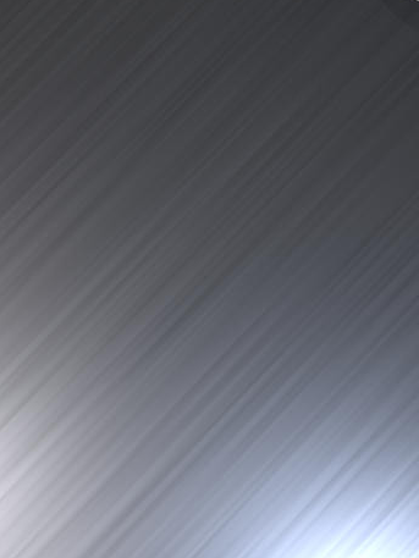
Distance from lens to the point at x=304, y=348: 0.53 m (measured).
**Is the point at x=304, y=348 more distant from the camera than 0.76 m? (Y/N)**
N

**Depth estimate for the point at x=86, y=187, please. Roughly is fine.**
Approx. 0.54 m

